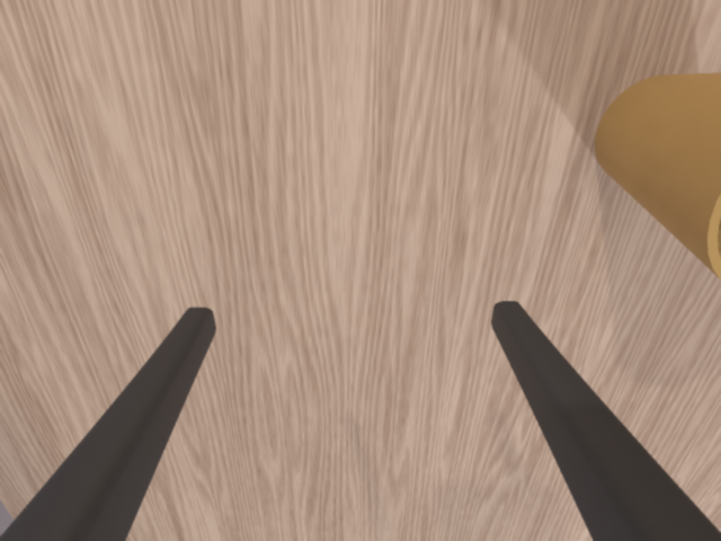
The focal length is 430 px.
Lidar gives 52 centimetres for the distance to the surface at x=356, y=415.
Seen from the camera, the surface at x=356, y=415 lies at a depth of 52 centimetres.
